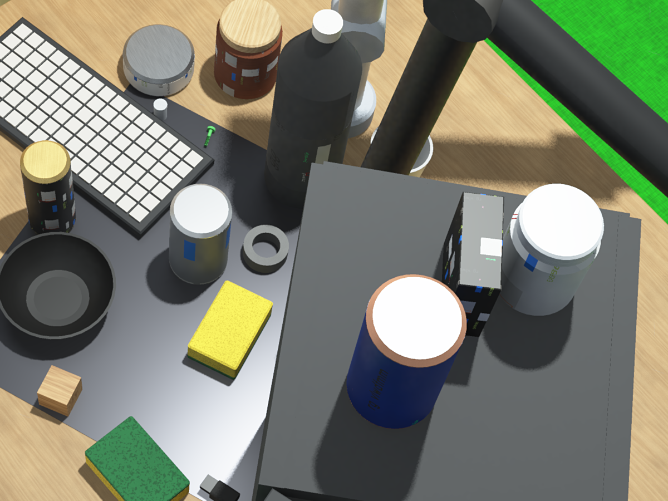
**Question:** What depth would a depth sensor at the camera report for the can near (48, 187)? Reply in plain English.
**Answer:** The distance from the camera to the can near (48, 187) is 1627mm.

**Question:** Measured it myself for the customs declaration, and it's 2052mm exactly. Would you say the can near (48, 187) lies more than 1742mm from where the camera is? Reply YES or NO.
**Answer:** YES

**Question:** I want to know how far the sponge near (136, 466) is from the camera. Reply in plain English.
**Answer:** The distance between the lens and the sponge near (136, 466) is 2007mm.

